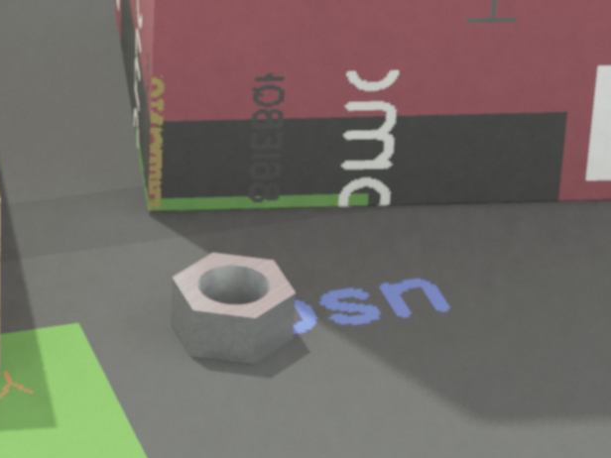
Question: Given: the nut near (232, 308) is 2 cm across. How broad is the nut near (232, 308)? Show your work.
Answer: Physical size = 2.0 cm (as stated)
No estimate is needed, so the answer is 2.0 cm.
